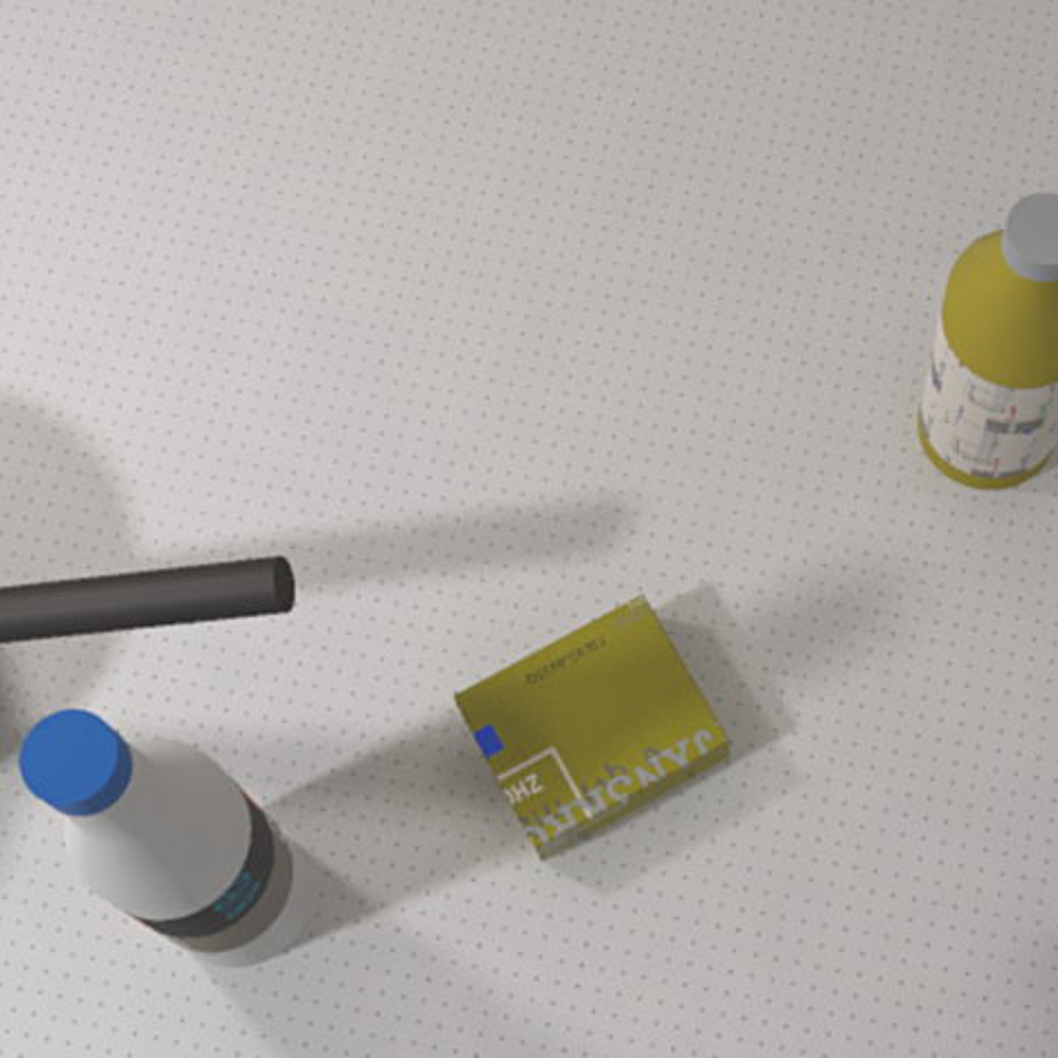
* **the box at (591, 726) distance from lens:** 82.2 centimeters
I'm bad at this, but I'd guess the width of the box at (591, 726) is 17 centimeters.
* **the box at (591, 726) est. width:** 8.9 centimeters
